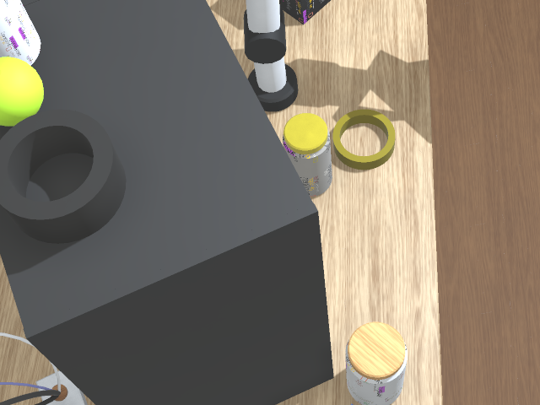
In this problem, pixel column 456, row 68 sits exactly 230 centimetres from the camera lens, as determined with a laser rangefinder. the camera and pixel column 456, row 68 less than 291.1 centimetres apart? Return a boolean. True
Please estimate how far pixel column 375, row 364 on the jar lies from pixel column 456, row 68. 136.5 centimetres
